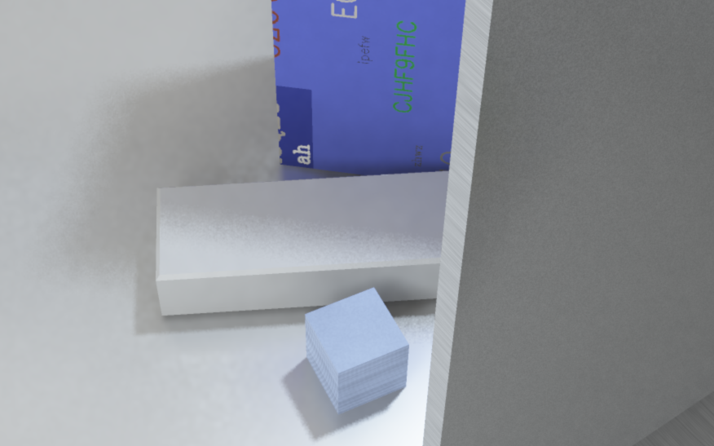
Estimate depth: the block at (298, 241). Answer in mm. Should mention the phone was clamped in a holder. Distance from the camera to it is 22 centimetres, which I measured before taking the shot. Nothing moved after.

220 millimetres

